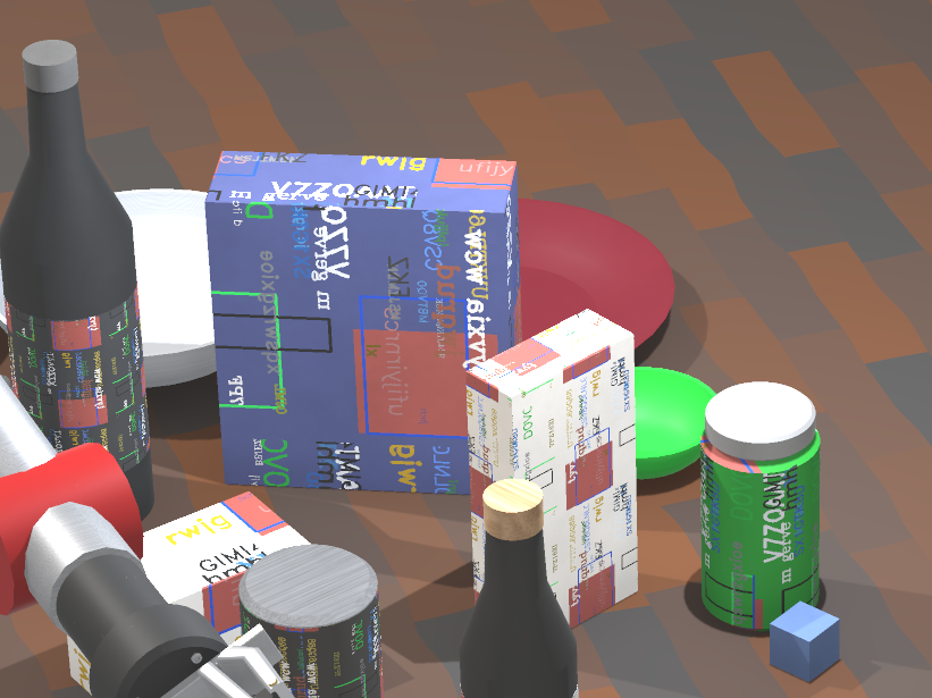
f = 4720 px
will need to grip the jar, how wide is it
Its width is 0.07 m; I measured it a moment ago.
0.07 m.
